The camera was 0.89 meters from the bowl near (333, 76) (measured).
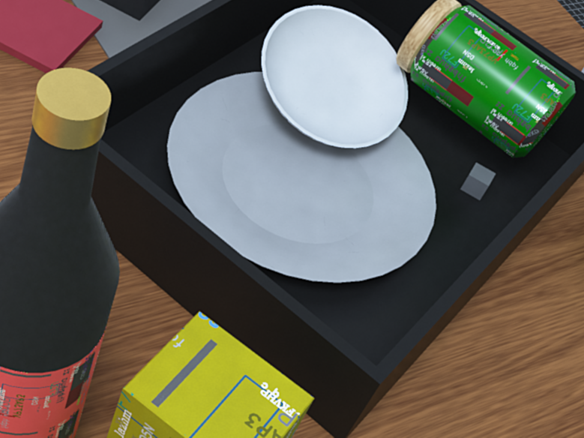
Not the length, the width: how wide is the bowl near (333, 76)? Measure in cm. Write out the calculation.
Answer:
Distance from the camera = 89.0 cm (from the question)
Endpoints: (277, 20), (390, 133)
Span in the image = √((390 − 277)² + (133 − 20)²) = 160 px
Focal length ≈ 1080 px
True span = distance from the camera × span in the image ÷ focal length = 89.0 × 160 ÷ 1080 = 13.2 cm
